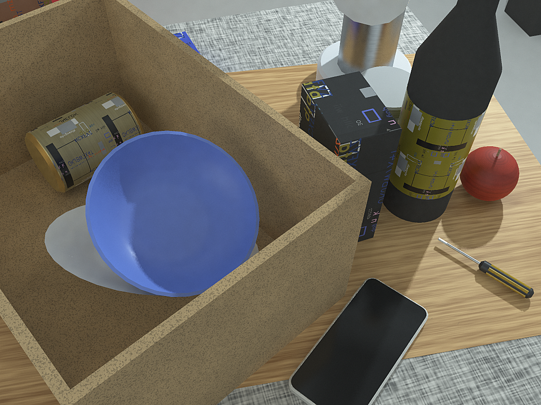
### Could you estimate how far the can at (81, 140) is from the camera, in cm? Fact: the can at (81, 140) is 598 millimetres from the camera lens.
59.8 centimetres

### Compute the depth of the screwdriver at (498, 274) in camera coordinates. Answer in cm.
about 56.8 centimetres

